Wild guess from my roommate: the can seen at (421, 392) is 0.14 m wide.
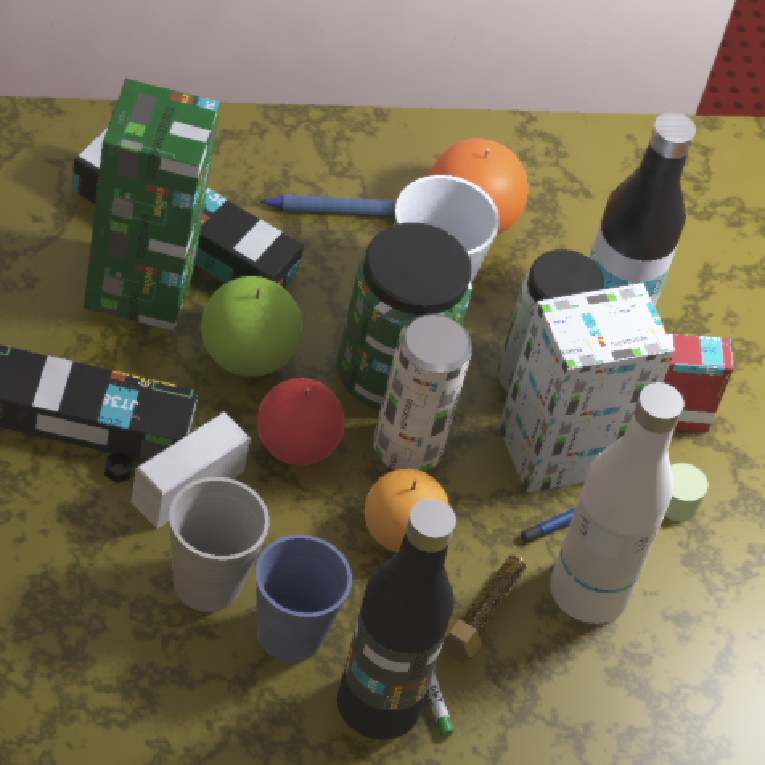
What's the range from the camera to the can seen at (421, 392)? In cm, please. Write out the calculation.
Actual size ≈ 5.1 cm
Edges: (388, 385), (456, 403)
Size in the image = sqrt((456 - 388)^2 + (403 - 385)^2) = 70 px
Focal length ≈ 2940 px
Distance from the camera = focal length * actual size / size in the image = 2940 * 5.1 / 70 = 214.2 cm
